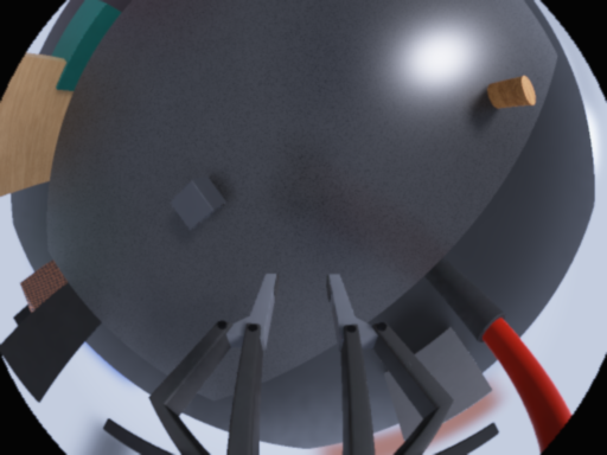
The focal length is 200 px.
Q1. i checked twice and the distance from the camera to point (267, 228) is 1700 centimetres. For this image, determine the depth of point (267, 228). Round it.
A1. About 21 centimetres, going by the photo. Is 1700 centimetres a typo?

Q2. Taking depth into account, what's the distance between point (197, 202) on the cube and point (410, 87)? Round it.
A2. approx. 25 centimetres

